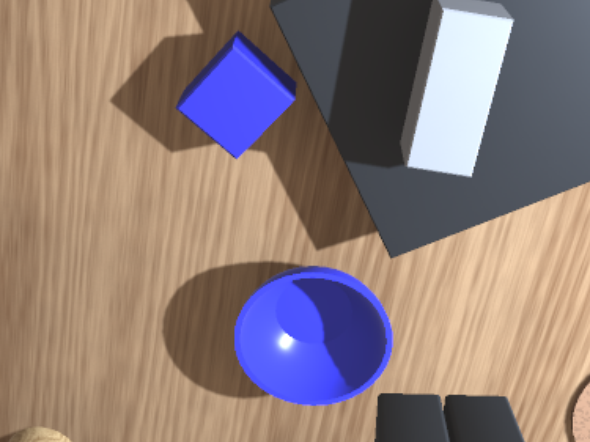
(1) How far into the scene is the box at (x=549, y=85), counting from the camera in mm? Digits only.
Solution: 387
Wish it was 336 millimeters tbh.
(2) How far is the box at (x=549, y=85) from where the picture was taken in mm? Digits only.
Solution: 387
